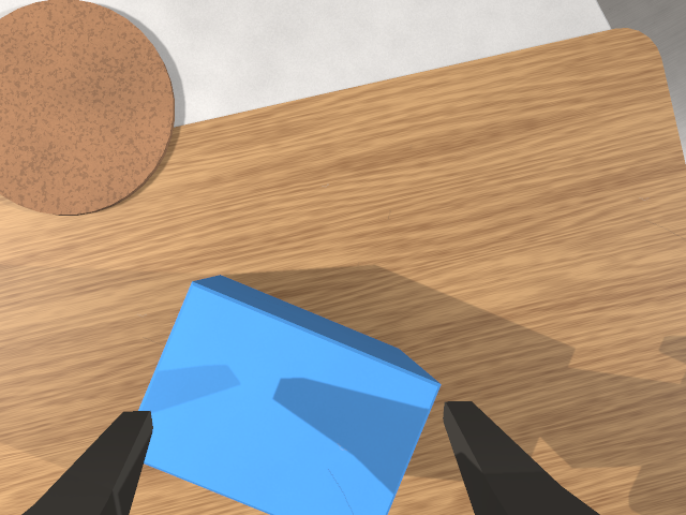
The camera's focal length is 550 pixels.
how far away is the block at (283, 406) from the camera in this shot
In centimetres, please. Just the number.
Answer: 17.1
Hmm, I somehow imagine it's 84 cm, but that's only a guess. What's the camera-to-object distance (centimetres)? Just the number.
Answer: 17.1
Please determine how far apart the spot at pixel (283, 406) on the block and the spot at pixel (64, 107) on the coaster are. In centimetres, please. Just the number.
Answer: 16.1
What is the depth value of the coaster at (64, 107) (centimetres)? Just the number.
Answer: 22.8
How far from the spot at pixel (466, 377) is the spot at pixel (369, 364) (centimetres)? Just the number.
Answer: 9.1
